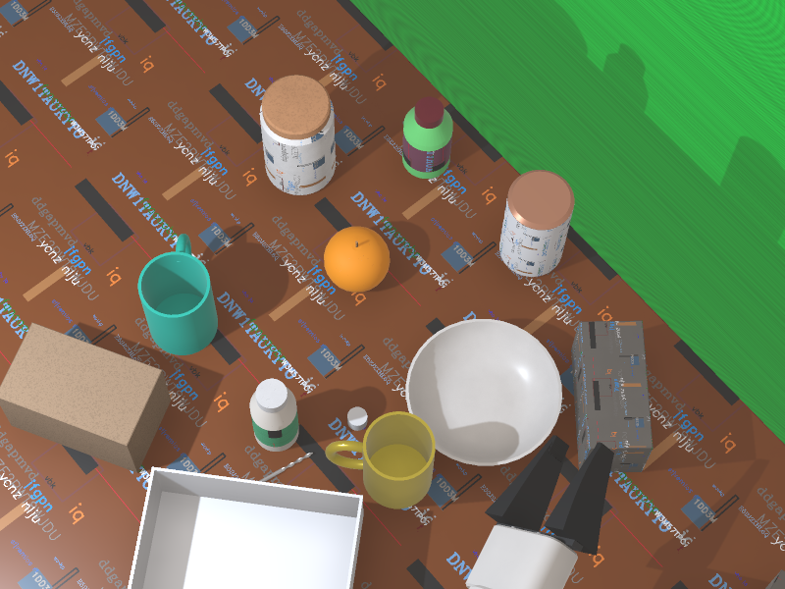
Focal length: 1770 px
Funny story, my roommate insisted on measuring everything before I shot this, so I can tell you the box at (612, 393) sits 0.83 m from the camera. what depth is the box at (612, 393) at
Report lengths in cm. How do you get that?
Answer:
Distance from the camera: about 83.0 cm (from the question)
So the depth is 83.0 cm.
